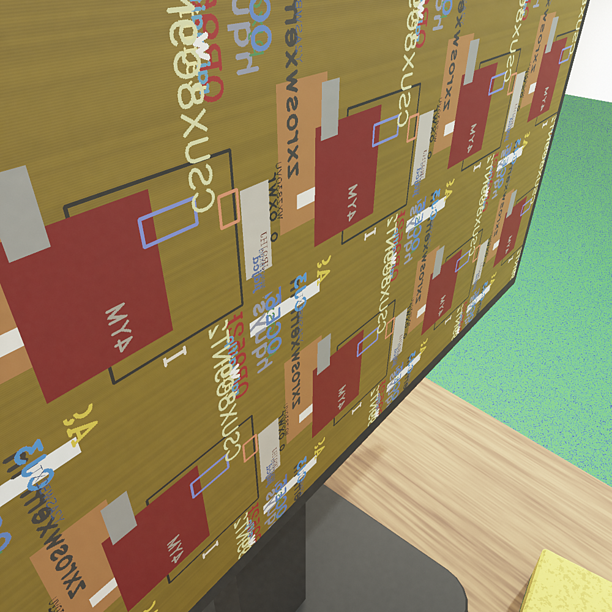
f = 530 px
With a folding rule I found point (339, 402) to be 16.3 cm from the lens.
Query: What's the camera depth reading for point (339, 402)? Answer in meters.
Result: No need to estimate: it's 0.163 m.
